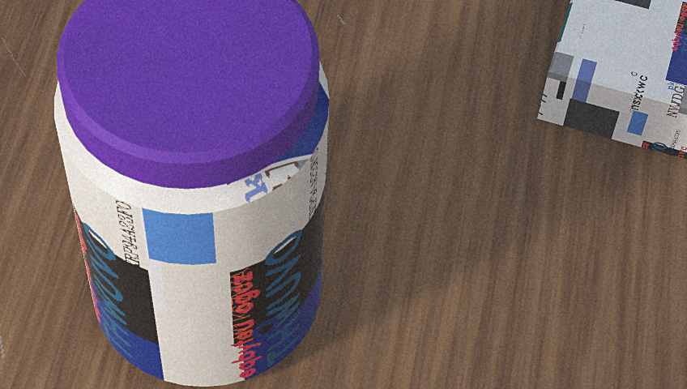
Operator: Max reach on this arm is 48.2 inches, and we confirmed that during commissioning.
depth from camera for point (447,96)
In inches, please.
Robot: 21
